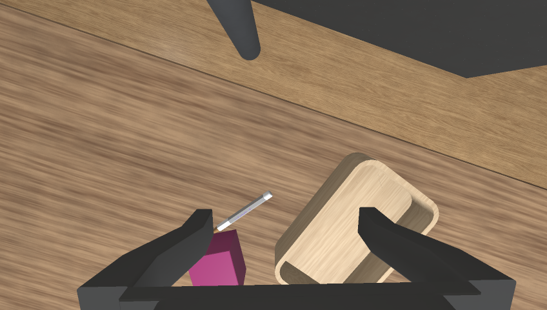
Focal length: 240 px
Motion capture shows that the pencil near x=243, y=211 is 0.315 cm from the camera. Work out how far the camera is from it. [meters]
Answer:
I think there's been a mix-up: it looks like 0.315 m, not 0.315 cm.
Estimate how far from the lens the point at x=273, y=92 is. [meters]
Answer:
It's about 1 m away.
